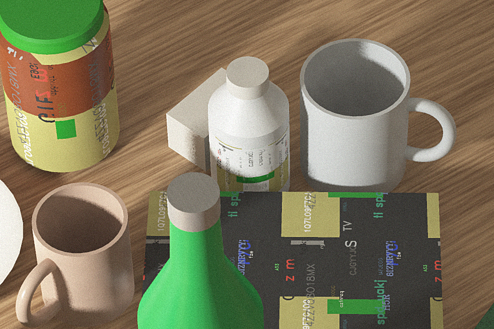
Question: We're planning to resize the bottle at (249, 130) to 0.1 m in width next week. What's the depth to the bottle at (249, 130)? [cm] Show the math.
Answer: Real size ≈ 5.7 cm
Edges: (208, 124), (289, 123)
Size in the image = √((289 − 208)² + (124 − 123)²) = 81 px
Focal length ≈ 2220 px
Depth = focal length × real size / size in the image = 2220 × 5.7 / 81 = 156.2 cm
